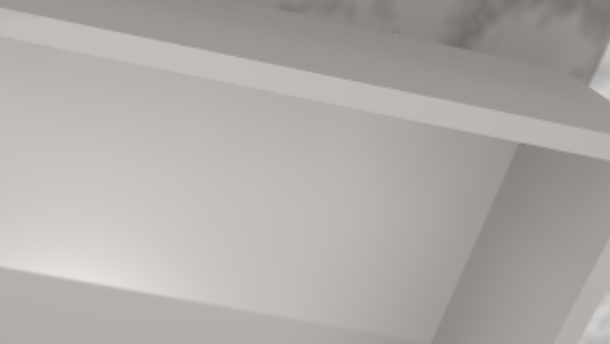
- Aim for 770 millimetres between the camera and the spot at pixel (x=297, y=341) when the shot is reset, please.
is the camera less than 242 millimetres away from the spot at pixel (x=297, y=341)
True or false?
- true
